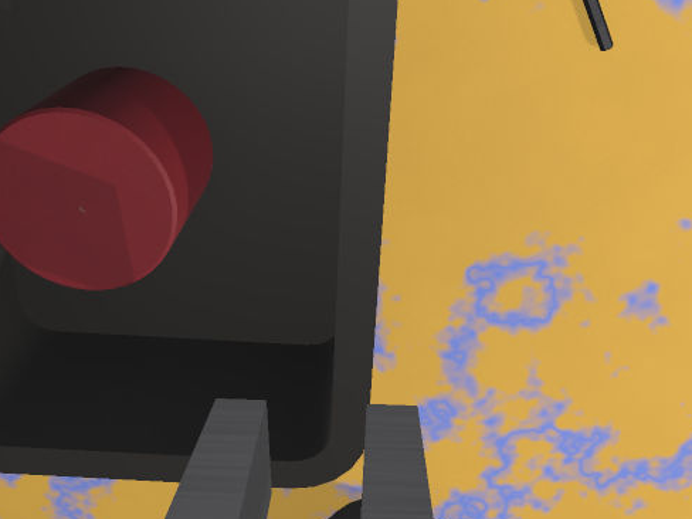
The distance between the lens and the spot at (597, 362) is 20 cm.
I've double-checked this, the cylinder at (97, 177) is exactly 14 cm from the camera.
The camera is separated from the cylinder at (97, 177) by 14 cm.
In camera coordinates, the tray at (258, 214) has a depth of 18 cm.
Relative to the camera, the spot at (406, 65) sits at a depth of 16 cm.
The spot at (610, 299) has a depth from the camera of 19 cm.
